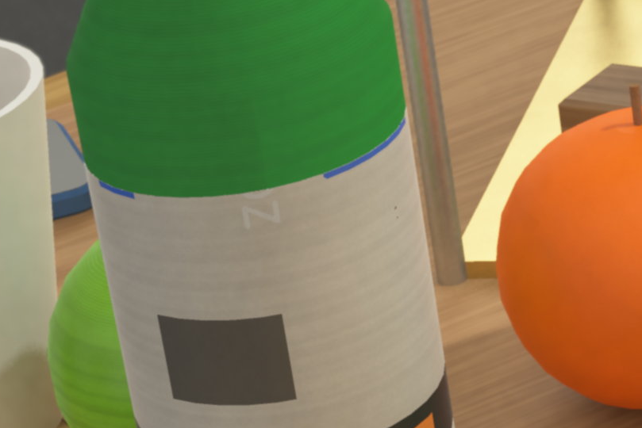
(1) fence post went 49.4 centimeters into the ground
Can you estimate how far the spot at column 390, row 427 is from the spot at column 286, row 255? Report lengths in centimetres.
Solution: The vector from the spot at column 286, row 255 to the spot at column 390, row 427 has a length of 4.8 centimeters.
